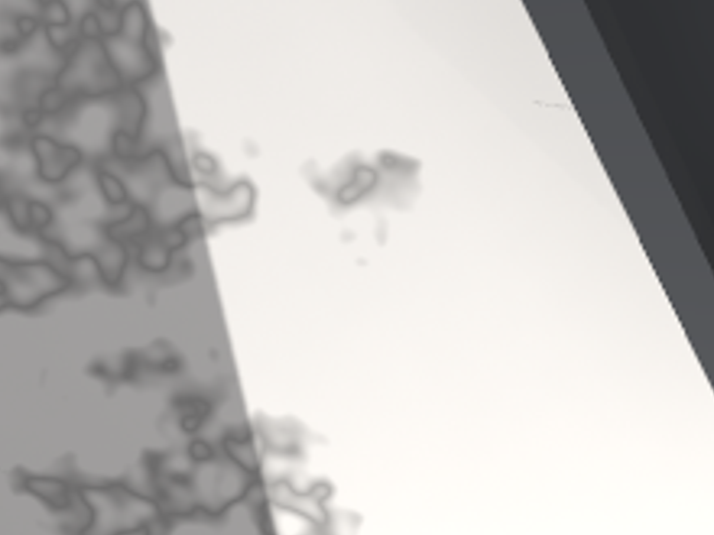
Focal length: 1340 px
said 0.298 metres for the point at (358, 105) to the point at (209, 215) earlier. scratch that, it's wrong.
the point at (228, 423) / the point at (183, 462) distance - 0.013 metres
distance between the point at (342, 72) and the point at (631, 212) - 0.07 metres
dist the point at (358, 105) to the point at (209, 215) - 0.035 metres
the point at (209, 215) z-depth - 0.25 metres
